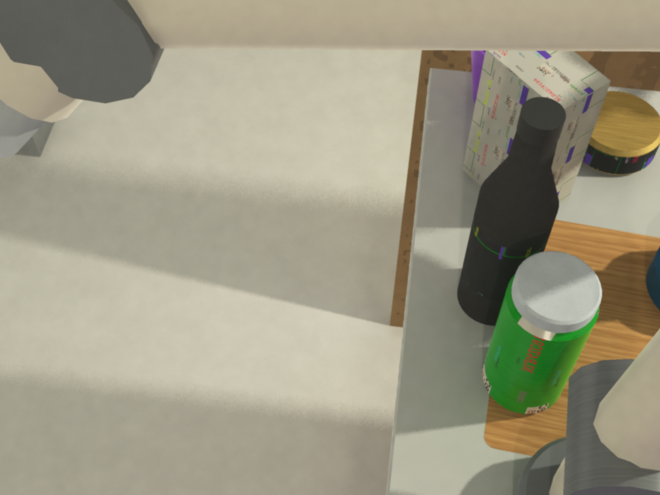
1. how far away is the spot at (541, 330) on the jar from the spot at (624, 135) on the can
Looks like 310 mm.
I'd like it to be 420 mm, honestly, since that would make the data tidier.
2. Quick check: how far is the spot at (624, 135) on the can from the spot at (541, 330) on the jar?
About 310 mm apart.
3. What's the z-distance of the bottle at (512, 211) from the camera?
Maybe 654 mm.
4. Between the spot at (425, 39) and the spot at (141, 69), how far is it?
approx 149 mm
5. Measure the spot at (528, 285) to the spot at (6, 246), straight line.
About 1507 mm.
